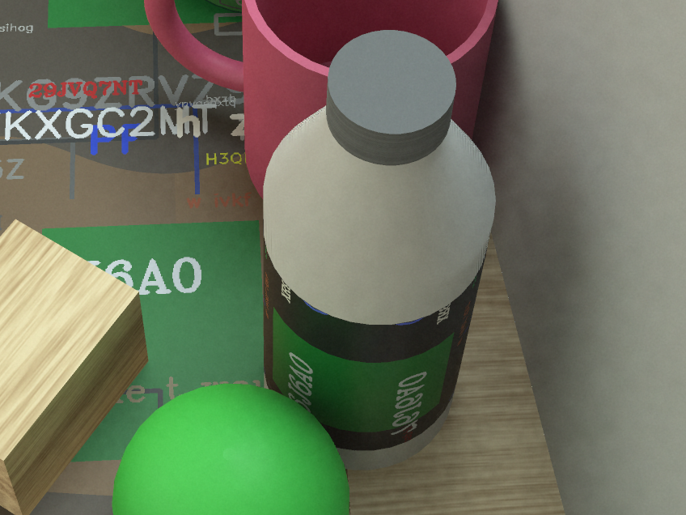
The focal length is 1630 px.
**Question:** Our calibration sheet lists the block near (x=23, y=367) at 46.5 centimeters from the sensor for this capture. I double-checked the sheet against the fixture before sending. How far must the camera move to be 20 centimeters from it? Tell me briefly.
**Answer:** It works out to 26.5 centimeters.

